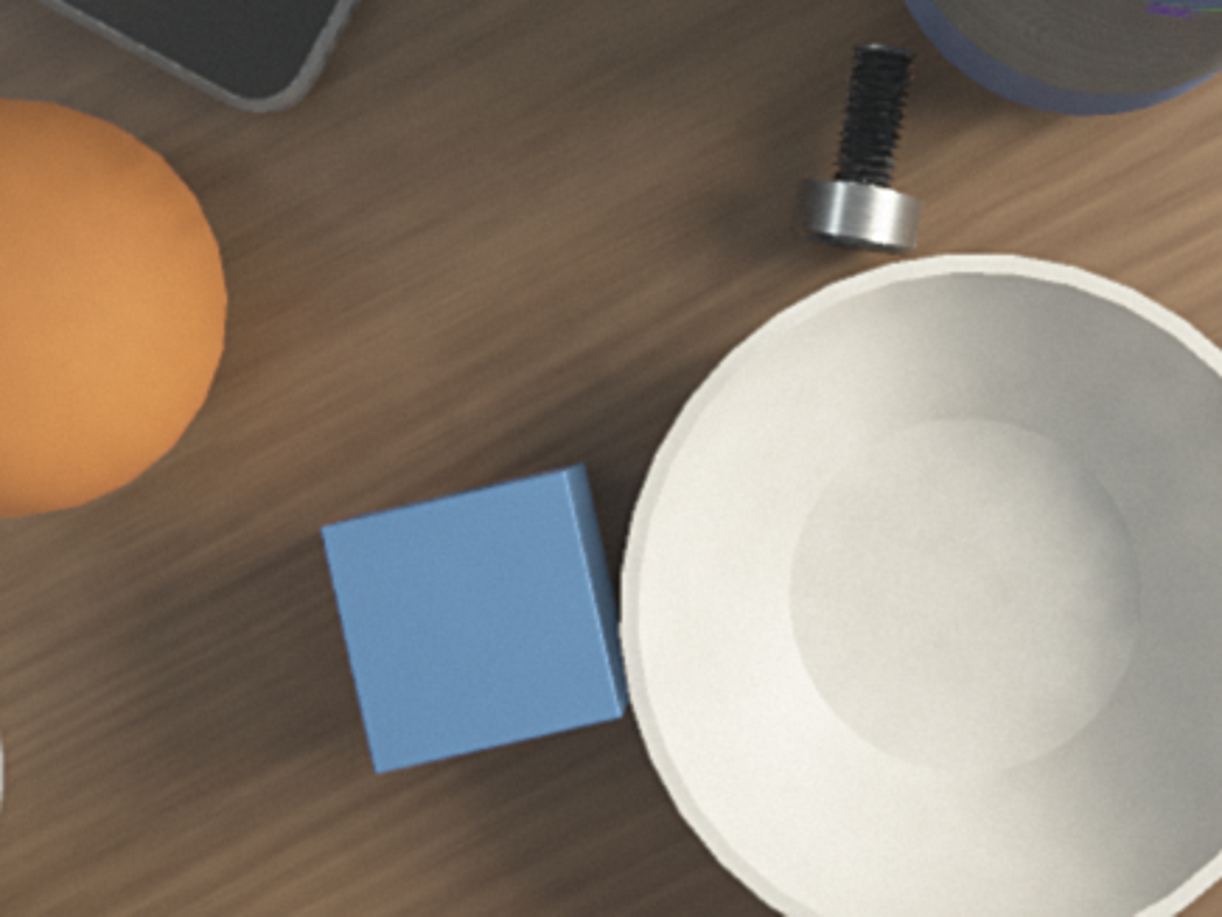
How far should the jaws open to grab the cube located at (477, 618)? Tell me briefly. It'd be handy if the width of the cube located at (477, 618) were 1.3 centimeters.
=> Looks like 4.5 centimeters.
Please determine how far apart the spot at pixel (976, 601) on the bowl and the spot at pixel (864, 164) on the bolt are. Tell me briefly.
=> approx 8.2 centimeters
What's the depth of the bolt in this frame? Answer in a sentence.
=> I'd say 48.8 centimeters.
